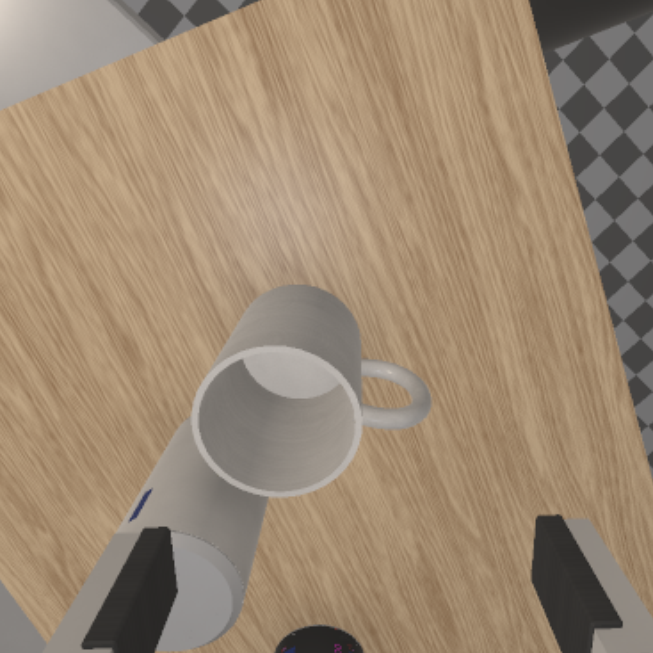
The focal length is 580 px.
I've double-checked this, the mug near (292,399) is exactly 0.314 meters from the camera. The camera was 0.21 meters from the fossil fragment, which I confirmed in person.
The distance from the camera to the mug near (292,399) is 0.314 meters.
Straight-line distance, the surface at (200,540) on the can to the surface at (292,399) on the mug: 0.103 meters.
